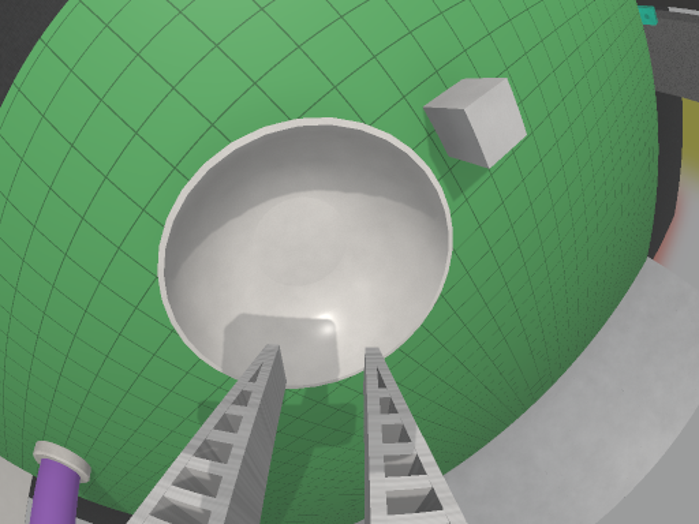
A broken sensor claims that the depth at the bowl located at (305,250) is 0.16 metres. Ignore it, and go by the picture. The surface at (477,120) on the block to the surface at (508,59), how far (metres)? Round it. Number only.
0.1
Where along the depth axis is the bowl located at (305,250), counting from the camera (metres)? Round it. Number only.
0.18
